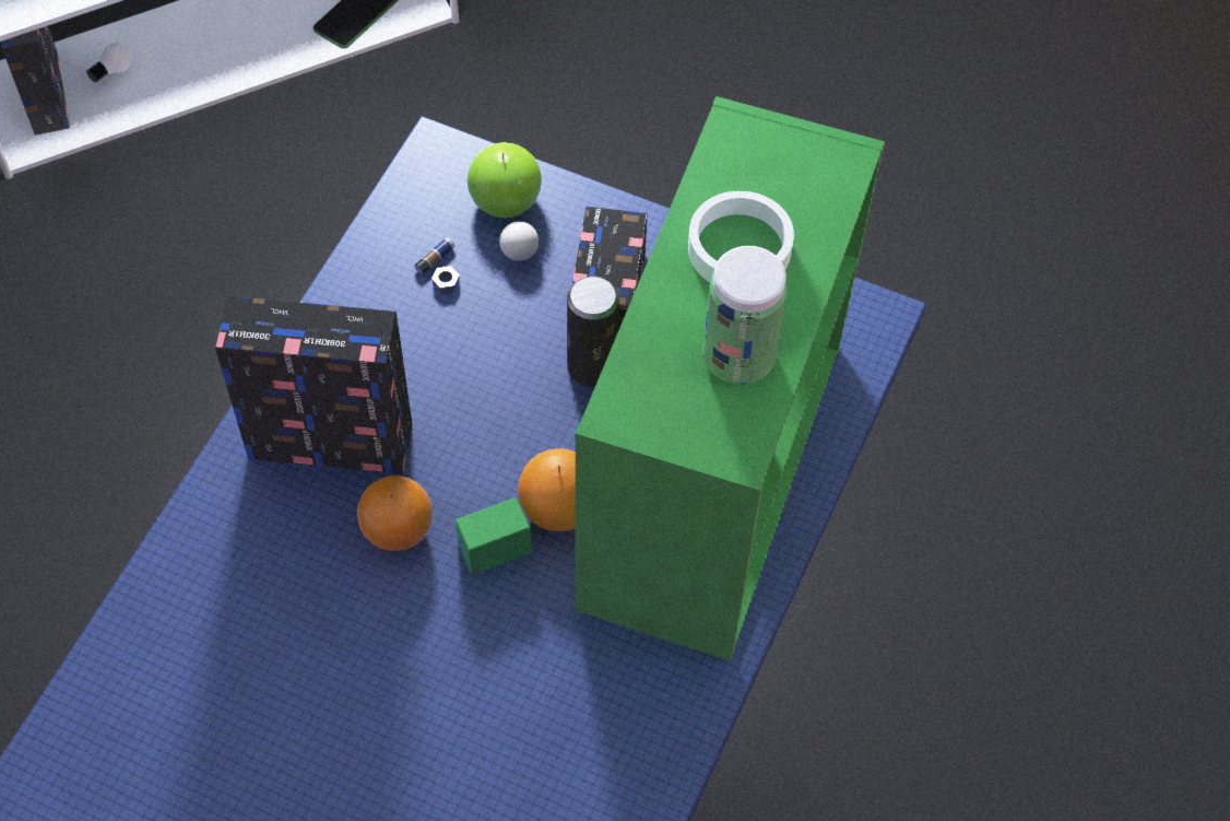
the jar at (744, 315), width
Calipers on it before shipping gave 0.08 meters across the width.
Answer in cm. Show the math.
Real span = 8.0 cm (given)
There's nothing to calculate: the width is 8.0 cm.
